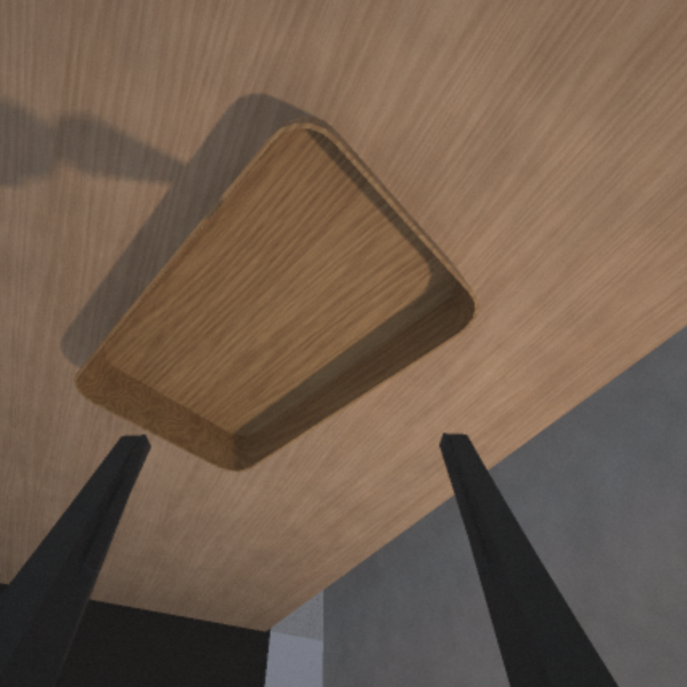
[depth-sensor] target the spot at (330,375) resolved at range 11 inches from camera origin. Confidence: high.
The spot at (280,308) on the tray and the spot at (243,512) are 11.7 inches apart.
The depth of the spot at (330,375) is 11 inches.
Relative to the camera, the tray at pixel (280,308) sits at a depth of 9.3 inches.
